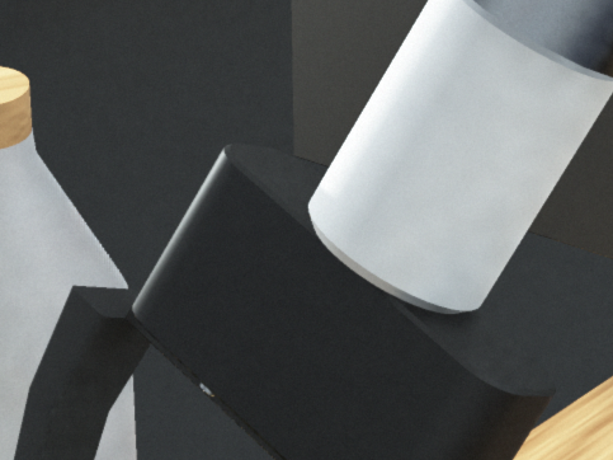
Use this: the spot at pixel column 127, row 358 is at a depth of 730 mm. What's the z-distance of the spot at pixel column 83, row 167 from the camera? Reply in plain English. 3243 mm.
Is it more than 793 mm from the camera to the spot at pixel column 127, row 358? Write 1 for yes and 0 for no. 0
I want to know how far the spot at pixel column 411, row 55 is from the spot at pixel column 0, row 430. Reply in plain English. I get 326 mm.
